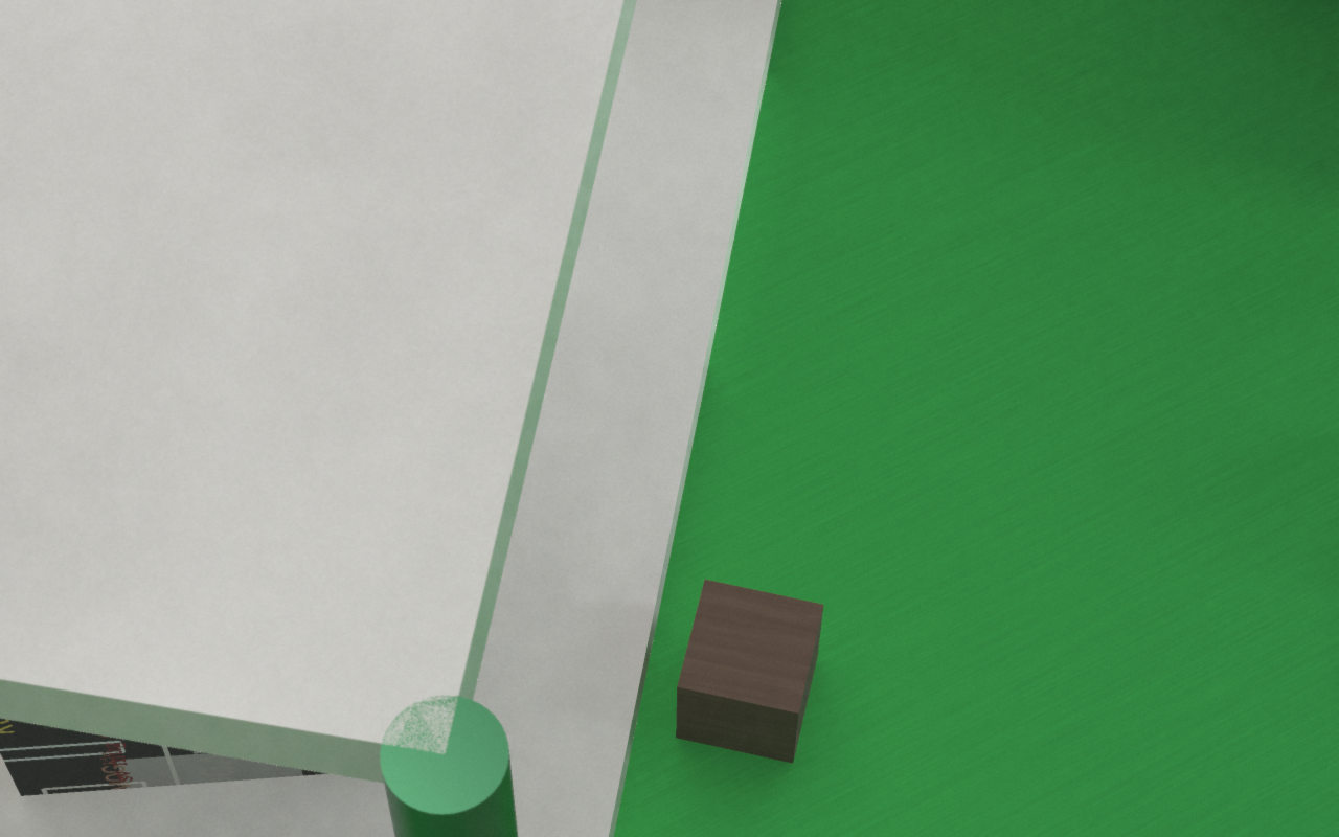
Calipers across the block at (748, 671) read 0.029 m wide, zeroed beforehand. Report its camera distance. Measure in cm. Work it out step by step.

Actual span ≈ 2.9 cm (given)
Endpoints: (685, 657), (811, 684)
Span in the image = √((811 − 685)² + (684 − 657)²) = 129 px
Focal length ≈ 2830 px
Depth = focal length × actual span ÷ span in the image = 2830 × 2.9 ÷ 129 = 63.6 cm
